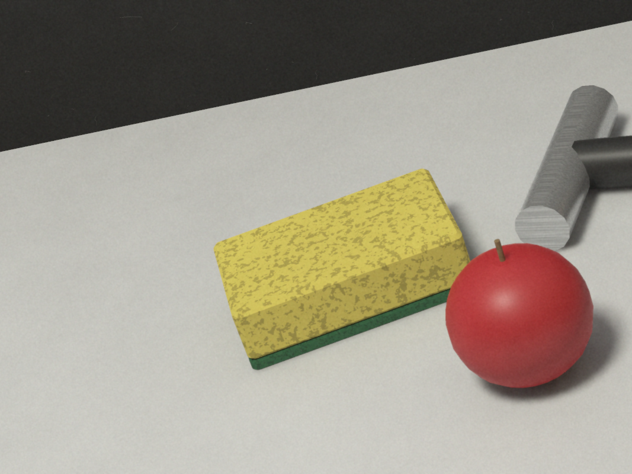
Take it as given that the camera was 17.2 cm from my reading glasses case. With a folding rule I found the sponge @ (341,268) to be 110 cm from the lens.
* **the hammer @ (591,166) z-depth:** 114.7 cm
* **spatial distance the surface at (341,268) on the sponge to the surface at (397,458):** 14.2 cm
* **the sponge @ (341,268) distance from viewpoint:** 110 cm
